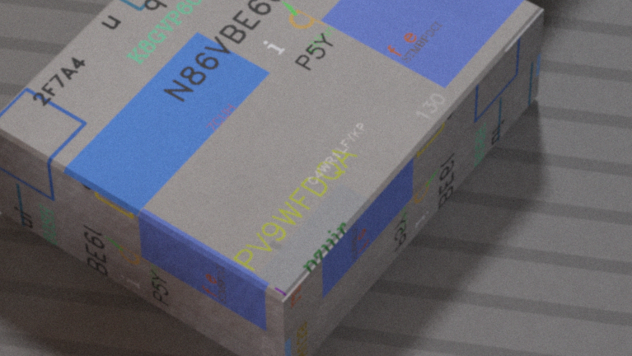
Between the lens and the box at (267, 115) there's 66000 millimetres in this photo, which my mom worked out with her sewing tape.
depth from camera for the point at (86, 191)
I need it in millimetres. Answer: About 561 millimetres
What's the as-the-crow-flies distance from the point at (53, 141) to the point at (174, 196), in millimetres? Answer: About 26 millimetres
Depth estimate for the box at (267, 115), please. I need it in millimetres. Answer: It looks closer to 568 millimetres, so I'd double-check that 66000 millimetres.
